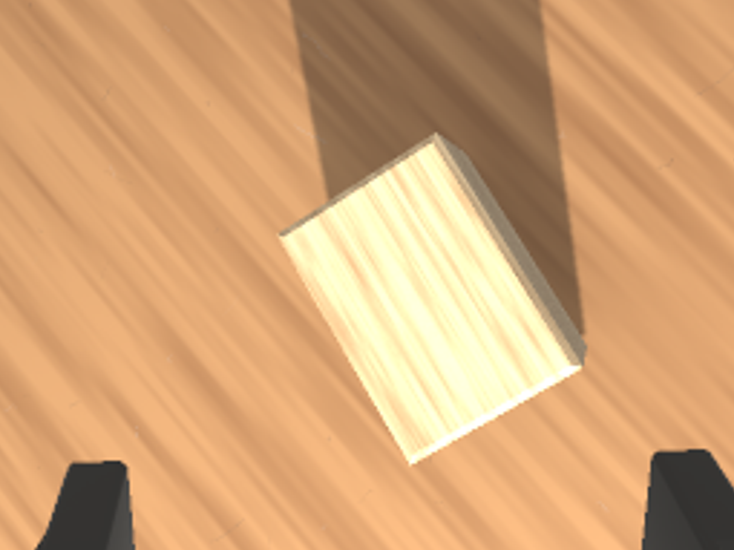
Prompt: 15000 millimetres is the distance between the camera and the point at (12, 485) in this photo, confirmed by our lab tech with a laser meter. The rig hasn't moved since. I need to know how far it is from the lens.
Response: I think there's been a mix-up: it looks like 271 millimetres, not 15000 millimetres.

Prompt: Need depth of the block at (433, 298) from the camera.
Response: 198 millimetres

